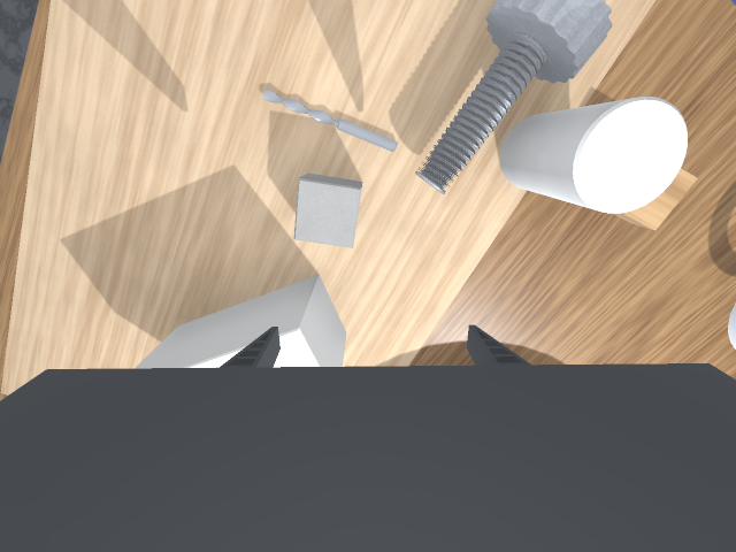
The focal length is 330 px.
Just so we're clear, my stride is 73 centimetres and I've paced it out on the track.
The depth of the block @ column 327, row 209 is 17 centimetres.
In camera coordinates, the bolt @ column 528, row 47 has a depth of 14 centimetres.
